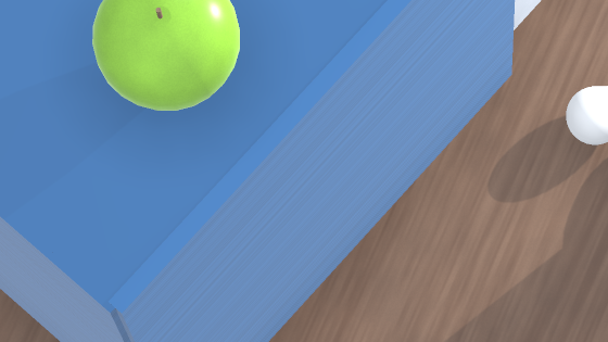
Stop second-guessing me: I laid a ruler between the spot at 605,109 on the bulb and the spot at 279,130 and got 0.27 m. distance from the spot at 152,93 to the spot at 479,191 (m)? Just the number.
0.31
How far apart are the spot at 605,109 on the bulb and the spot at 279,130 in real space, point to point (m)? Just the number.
0.27
